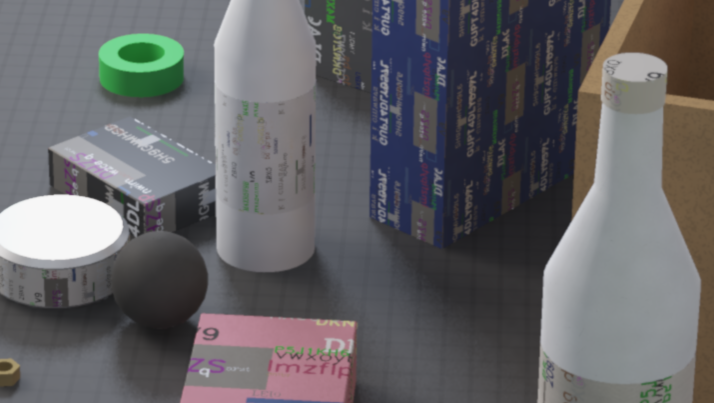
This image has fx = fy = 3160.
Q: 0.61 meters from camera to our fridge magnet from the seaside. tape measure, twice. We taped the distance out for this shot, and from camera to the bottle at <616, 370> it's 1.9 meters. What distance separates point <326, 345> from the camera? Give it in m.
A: That's 2.2 meters.
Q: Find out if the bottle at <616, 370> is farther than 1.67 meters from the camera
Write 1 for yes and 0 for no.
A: 1
